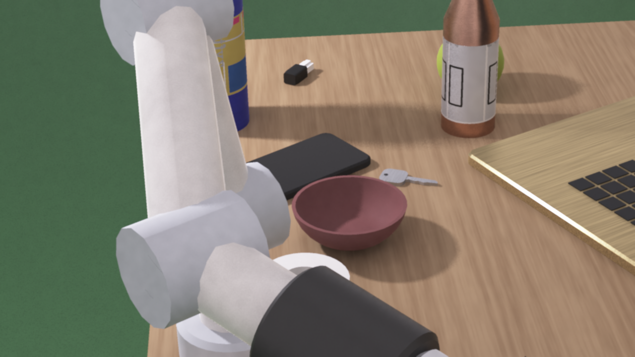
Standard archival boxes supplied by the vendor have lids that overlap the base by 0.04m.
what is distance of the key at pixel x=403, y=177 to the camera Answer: about 1.138m
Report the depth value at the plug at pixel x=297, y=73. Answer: about 1.309m
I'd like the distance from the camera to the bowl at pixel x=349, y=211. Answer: about 1.085m
